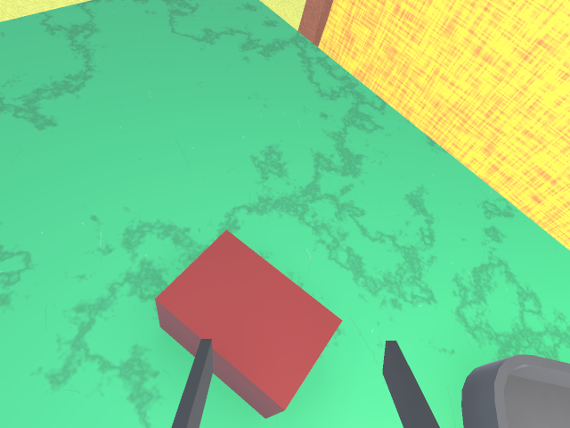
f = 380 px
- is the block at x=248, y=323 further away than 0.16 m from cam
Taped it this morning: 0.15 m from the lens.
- no
